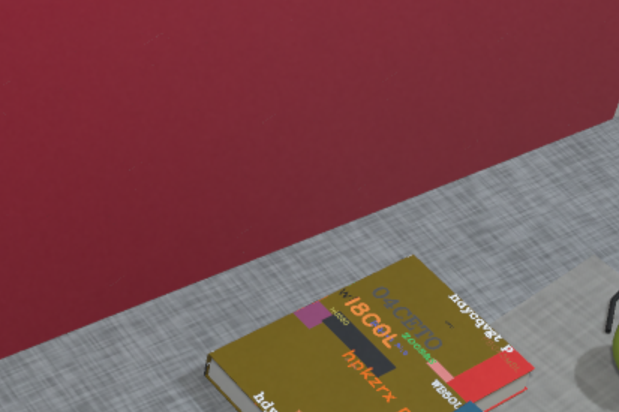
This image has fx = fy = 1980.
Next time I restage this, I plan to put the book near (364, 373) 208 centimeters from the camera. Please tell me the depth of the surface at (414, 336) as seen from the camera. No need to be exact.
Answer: 136 centimeters.
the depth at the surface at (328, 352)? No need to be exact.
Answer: 134 centimeters.
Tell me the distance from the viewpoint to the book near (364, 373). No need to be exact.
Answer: 133 centimeters.
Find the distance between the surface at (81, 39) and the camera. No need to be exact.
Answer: 145 centimeters.
